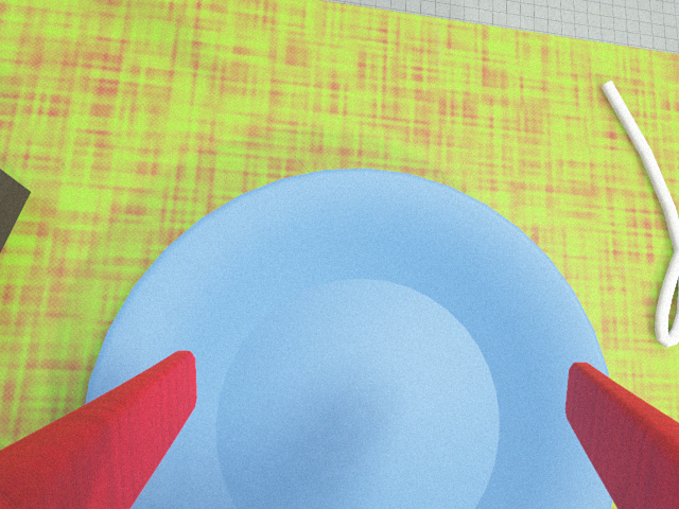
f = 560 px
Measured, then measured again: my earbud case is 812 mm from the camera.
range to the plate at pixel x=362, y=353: 257 mm
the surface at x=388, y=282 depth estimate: 266 mm
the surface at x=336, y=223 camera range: 259 mm
